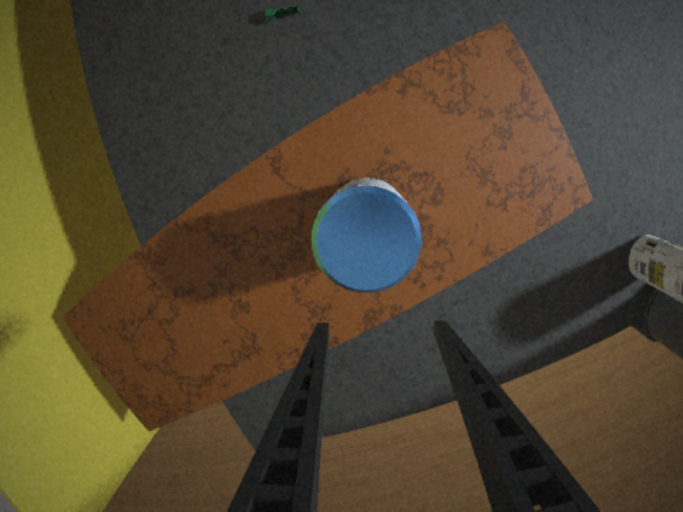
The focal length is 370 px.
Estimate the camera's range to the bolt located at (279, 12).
293 millimeters
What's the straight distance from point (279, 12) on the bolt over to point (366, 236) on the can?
237 millimeters
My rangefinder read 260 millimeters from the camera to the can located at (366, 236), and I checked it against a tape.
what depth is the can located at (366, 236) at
260 millimeters
